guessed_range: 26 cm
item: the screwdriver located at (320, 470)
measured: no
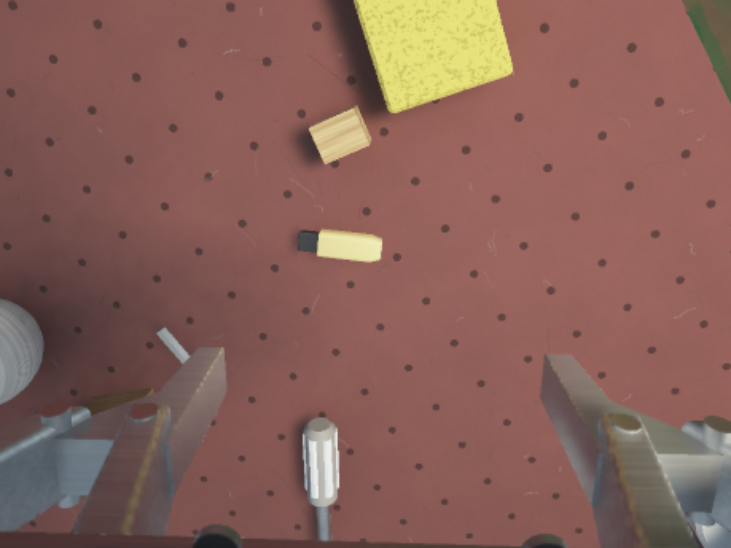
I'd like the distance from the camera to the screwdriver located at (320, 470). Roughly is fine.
36 cm.

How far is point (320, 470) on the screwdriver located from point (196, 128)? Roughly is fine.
23 cm.

